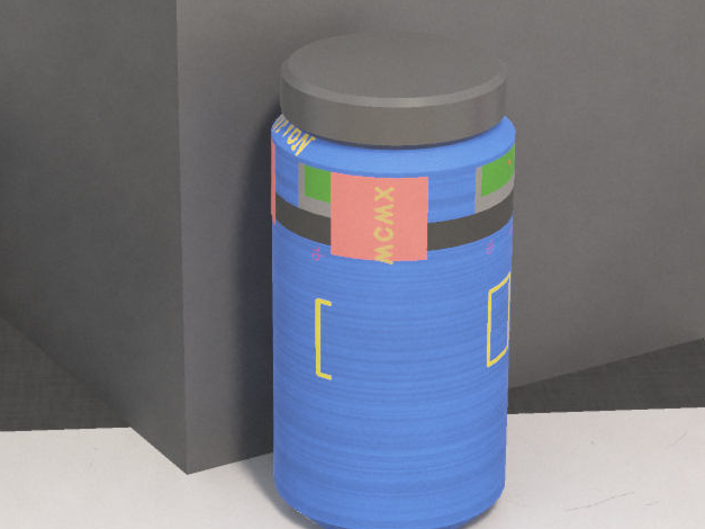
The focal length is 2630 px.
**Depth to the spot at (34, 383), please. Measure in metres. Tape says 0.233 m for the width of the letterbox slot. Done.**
0.869

